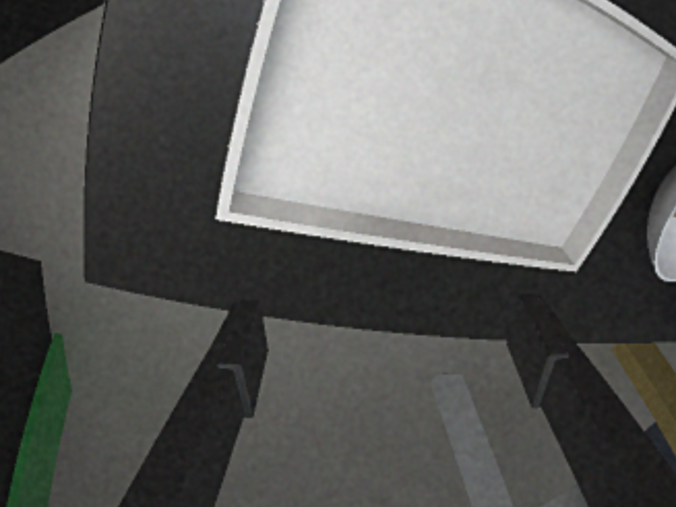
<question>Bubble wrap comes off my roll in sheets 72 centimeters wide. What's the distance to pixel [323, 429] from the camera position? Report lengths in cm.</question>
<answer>229.5 centimeters</answer>
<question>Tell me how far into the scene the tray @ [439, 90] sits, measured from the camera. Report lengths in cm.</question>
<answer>23.8 centimeters</answer>
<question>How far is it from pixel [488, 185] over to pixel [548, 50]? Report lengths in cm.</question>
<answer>9.8 centimeters</answer>
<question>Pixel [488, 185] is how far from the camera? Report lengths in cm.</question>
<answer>28.6 centimeters</answer>
